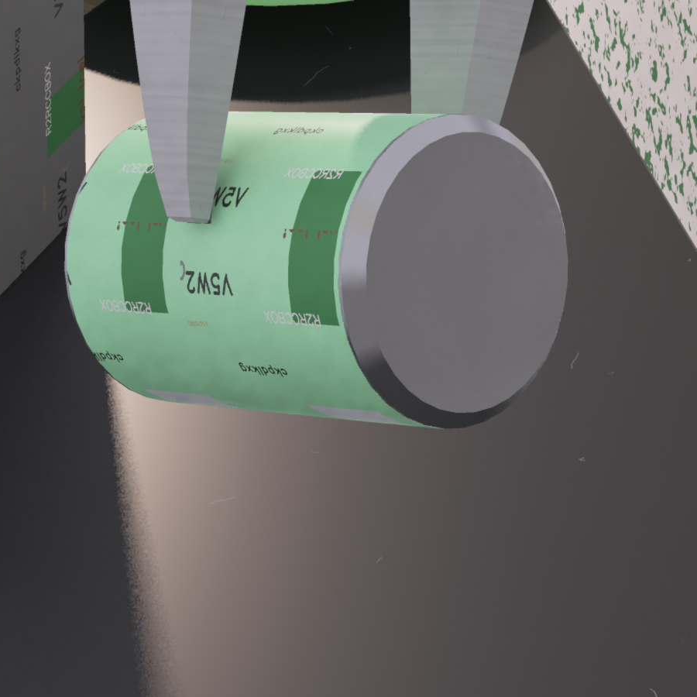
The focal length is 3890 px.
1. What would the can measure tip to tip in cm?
roughly 12.6 centimetres
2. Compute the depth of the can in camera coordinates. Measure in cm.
roughly 89.4 centimetres
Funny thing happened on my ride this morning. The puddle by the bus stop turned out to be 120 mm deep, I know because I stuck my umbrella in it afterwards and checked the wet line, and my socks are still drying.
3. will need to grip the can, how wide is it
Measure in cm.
roughly 7.3 centimetres
